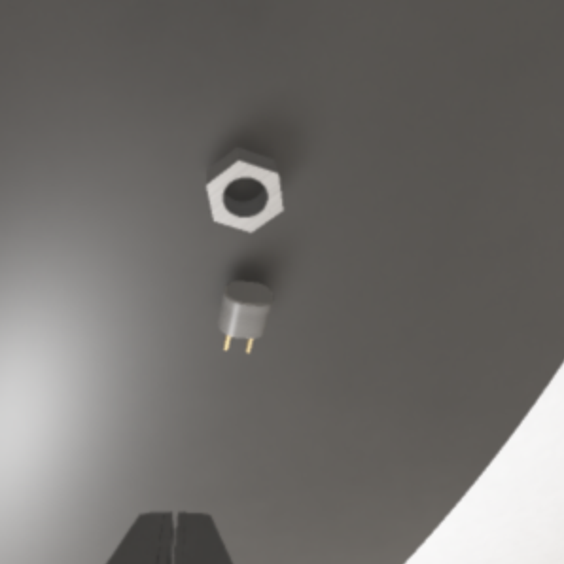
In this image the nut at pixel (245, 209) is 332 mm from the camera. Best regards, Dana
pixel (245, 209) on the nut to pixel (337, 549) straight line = 530 mm
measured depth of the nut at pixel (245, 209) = 332 mm
